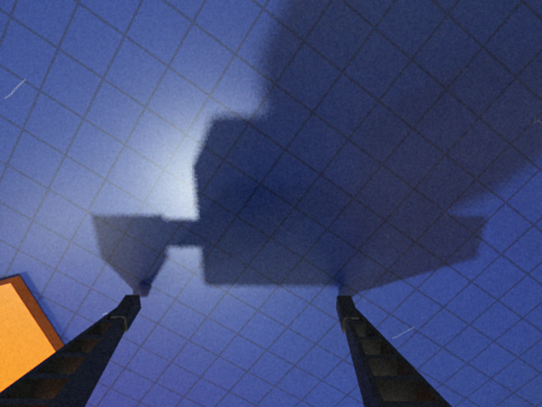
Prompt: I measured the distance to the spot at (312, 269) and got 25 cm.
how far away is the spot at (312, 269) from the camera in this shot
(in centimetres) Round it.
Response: 25 cm.

